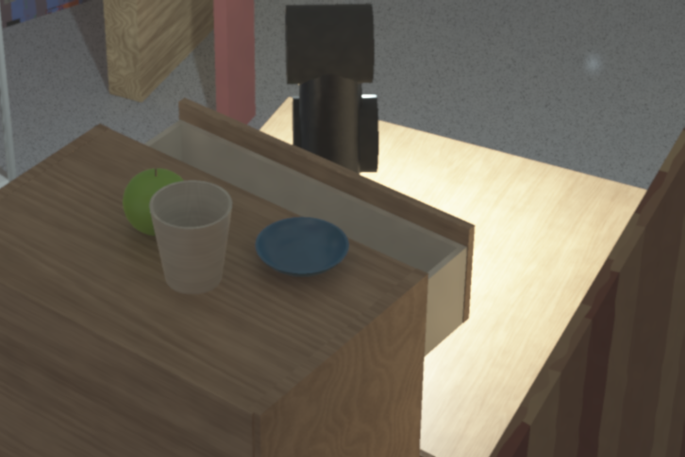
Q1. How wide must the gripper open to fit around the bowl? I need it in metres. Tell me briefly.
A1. Around 0.1 m across.

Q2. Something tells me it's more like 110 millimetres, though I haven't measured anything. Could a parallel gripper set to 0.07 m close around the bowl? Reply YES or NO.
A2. NO

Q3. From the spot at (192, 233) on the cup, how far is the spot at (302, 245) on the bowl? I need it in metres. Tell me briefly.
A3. About 0.17 m apart.

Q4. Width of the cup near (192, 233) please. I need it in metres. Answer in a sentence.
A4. It's about 0.08 m across.

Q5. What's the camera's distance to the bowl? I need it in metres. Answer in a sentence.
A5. It's about 2.33 m away.

